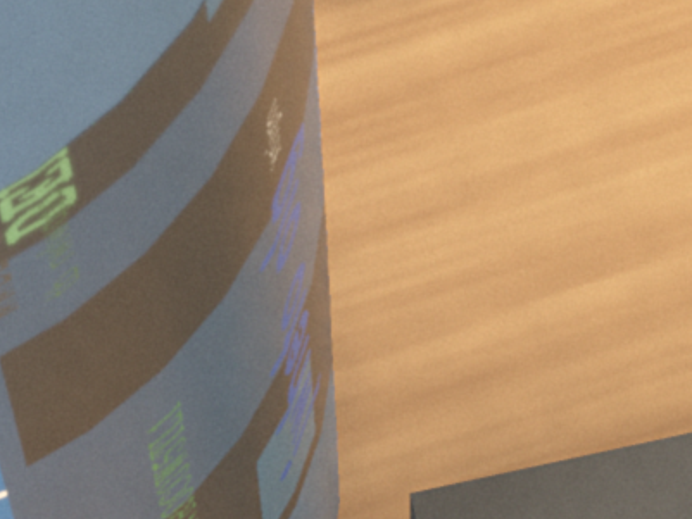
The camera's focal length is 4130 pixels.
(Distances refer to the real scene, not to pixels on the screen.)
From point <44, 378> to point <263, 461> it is 2.4 in.
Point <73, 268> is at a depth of 11.6 in.
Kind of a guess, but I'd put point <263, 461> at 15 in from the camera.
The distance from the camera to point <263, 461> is 14.4 in.
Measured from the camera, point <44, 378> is 12.1 in away.
